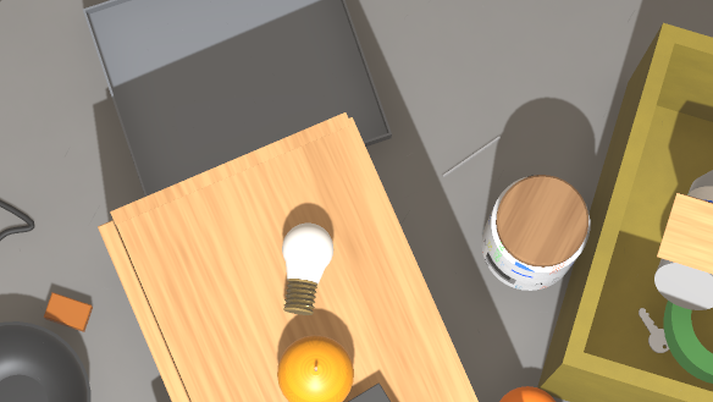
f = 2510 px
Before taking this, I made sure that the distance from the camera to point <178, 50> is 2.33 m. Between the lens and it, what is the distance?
2.33 m.
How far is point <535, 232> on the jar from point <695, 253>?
Approx. 0.15 m.
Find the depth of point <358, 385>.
Approx. 2.08 m.
